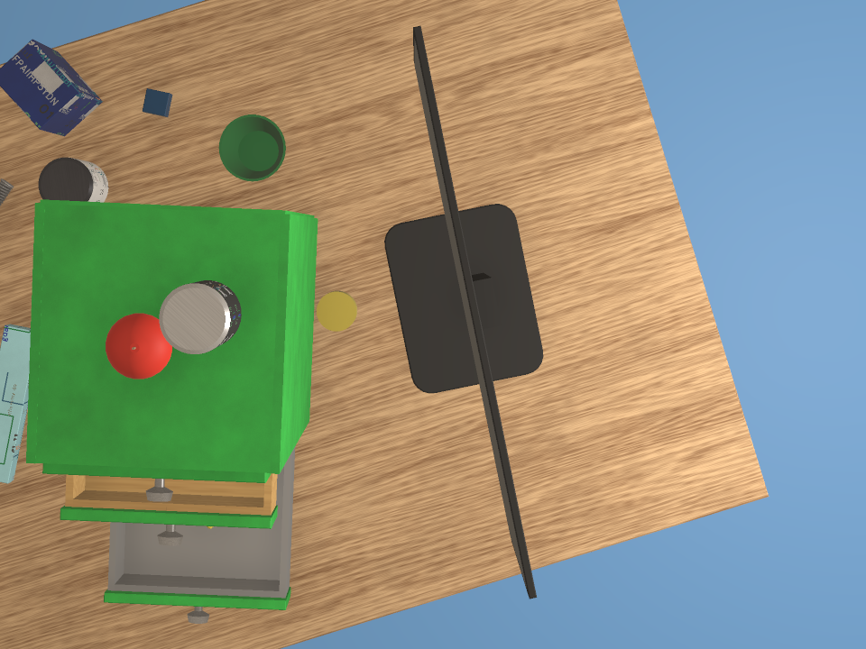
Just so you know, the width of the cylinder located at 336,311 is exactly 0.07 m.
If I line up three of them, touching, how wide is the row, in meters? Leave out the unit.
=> 0.21
